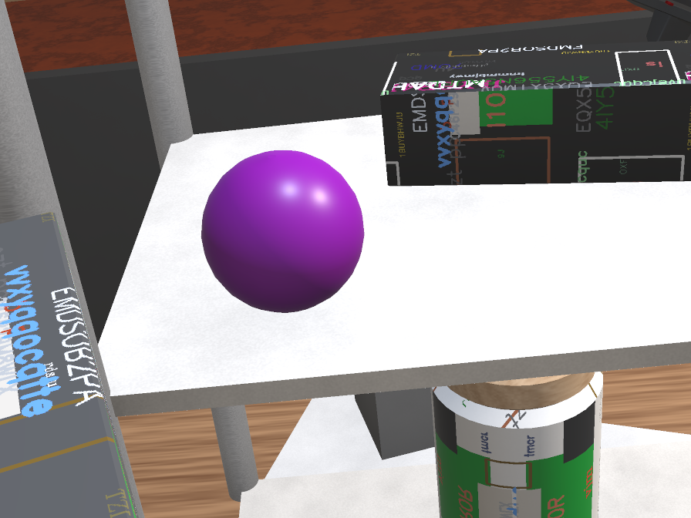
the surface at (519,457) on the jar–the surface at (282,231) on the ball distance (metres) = 0.166
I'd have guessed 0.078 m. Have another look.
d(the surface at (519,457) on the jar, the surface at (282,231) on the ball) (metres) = 0.166
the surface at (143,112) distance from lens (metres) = 0.753
